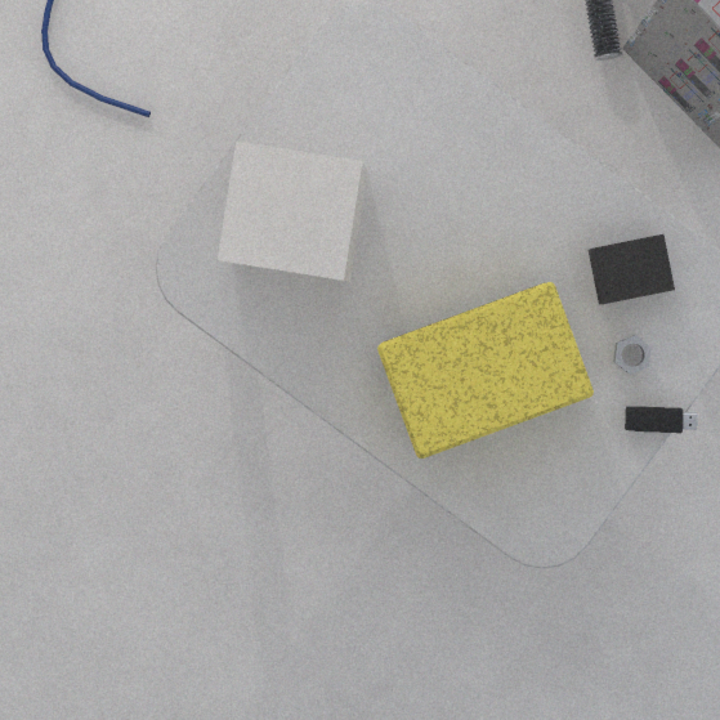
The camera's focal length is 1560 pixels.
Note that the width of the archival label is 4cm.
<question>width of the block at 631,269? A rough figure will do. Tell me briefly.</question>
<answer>4cm, roughly.</answer>
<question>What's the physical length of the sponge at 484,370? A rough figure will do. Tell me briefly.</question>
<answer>9cm or so.</answer>
